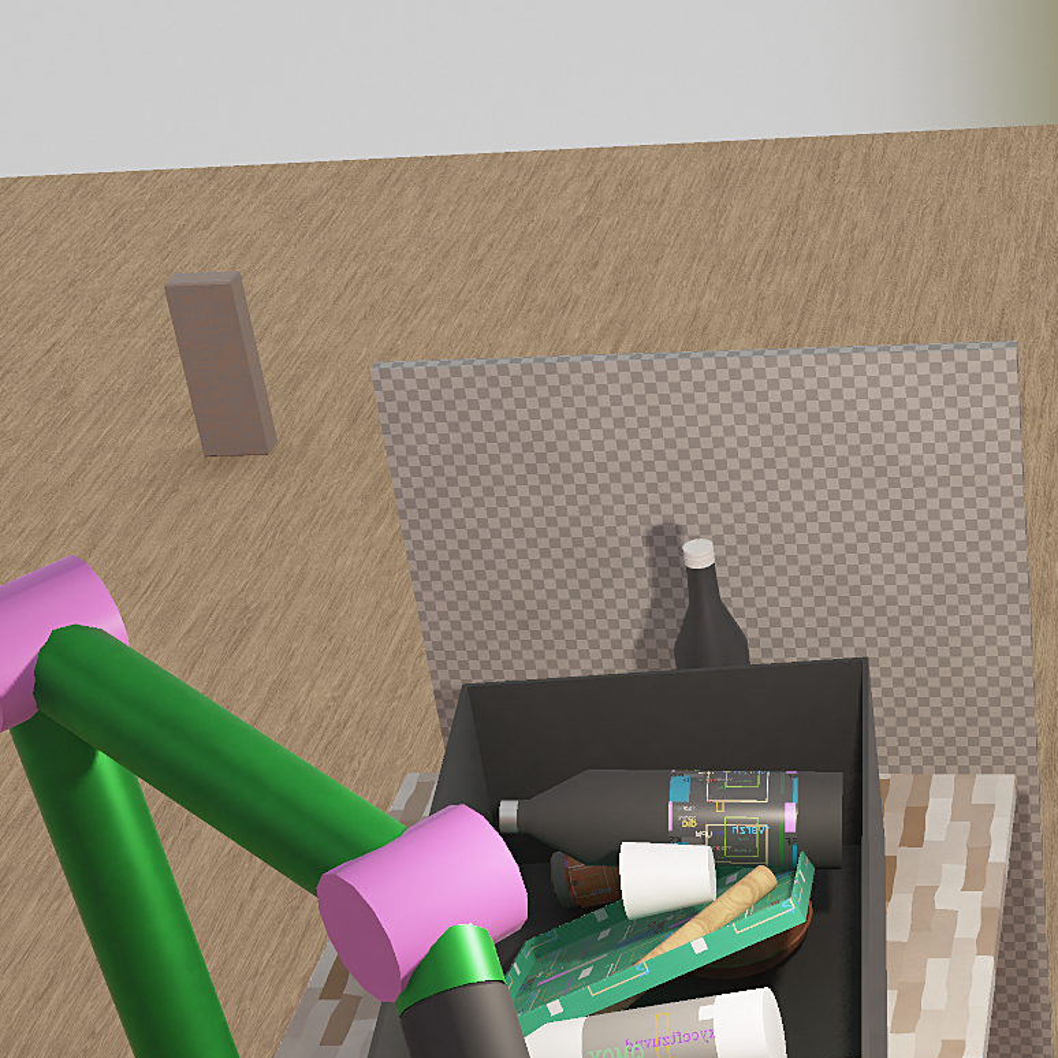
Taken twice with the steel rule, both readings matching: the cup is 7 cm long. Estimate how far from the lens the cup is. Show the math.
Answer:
Real size ≈ 7.0 cm (given)
Opposite edges: (621, 880), (715, 880)
Size in pixels = 715 - 621 = 94 px
Focal length ≈ 2530 px
Depth = focal length · real size / size in pixels = 2530 · 7.0 / 94 = 188.4 cm
